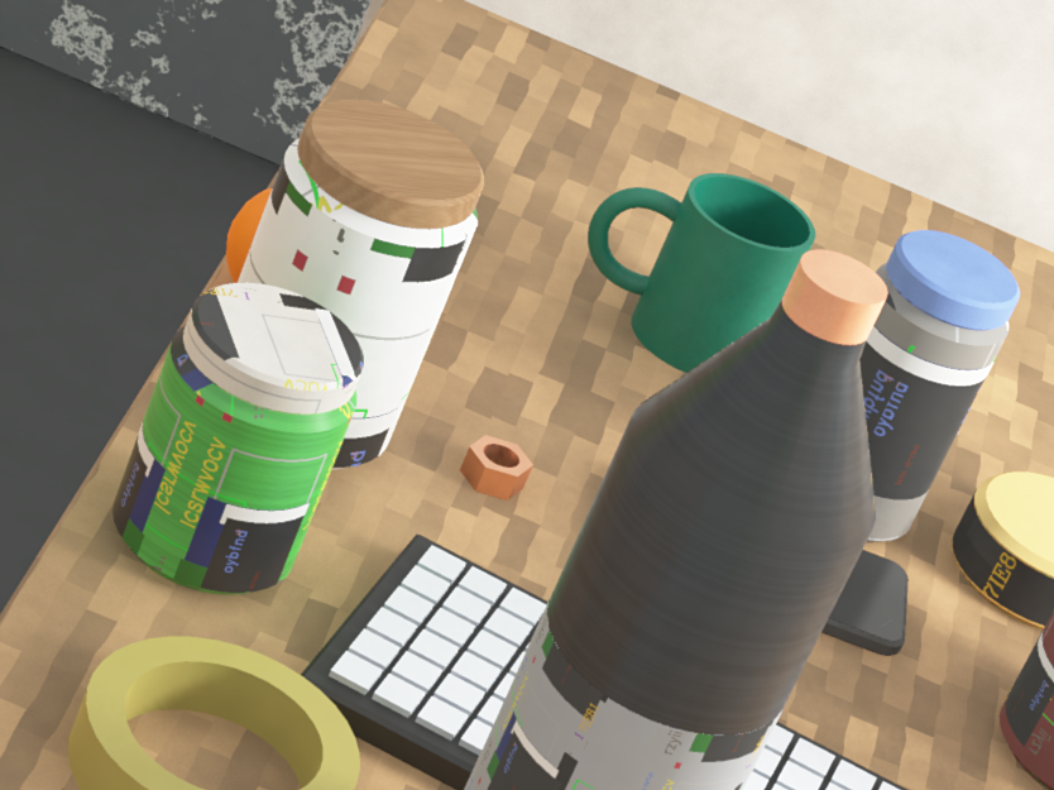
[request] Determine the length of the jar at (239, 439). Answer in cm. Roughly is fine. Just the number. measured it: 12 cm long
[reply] 12
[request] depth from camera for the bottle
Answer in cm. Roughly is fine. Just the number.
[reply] 109
